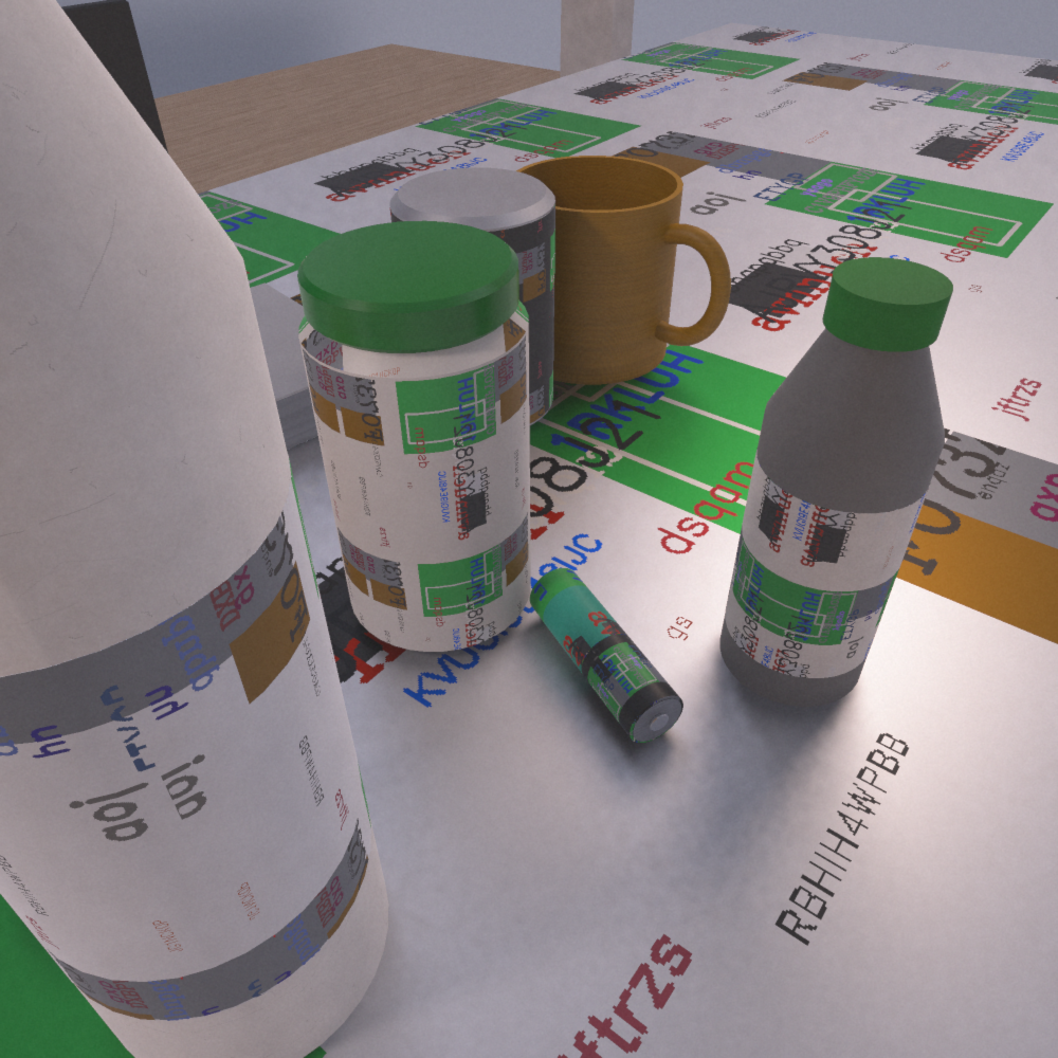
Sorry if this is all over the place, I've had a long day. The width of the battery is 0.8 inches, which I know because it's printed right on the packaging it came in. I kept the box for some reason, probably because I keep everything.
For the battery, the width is 0.8 inches.
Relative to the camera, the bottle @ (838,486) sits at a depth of 9.4 inches.
